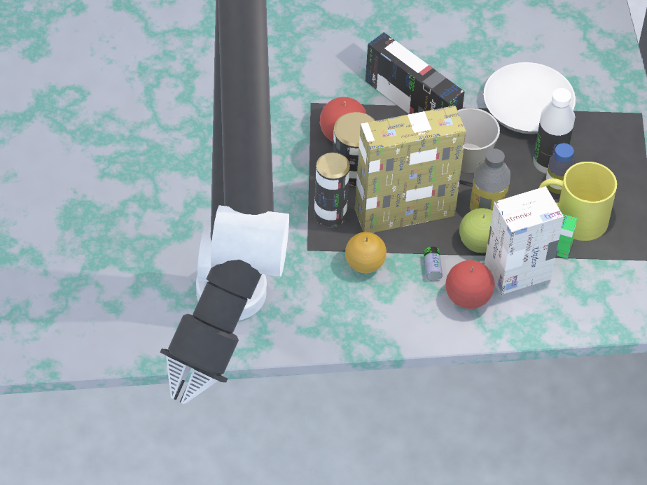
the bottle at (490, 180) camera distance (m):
3.31
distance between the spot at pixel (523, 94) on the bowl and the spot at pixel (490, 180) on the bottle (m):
0.31
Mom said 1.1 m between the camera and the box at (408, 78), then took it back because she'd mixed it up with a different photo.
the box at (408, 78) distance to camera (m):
3.47
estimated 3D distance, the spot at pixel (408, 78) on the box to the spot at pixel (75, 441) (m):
1.1
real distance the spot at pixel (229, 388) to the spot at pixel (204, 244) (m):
1.02
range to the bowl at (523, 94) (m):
3.56
